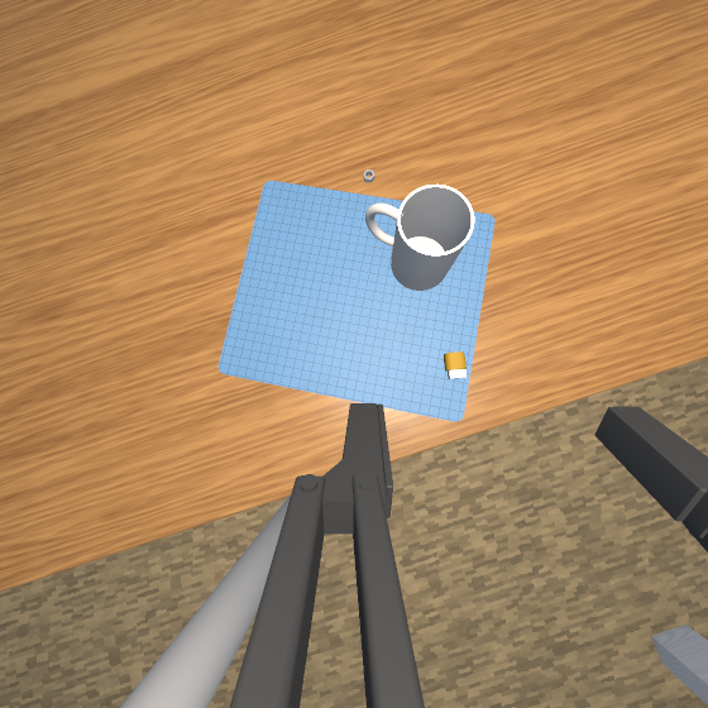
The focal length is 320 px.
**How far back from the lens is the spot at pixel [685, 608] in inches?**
41.9 in

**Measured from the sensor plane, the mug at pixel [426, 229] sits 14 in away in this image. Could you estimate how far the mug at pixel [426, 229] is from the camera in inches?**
14 in

